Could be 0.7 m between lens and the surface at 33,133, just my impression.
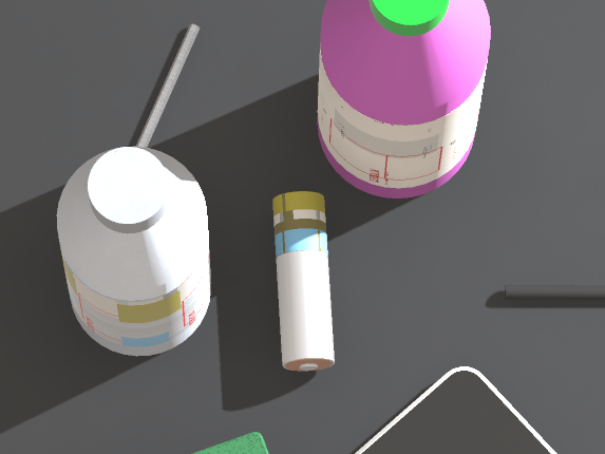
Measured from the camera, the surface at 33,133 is 1.63 m away.
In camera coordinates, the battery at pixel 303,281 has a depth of 1.59 m.
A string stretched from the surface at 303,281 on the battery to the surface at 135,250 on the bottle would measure 0.12 m.
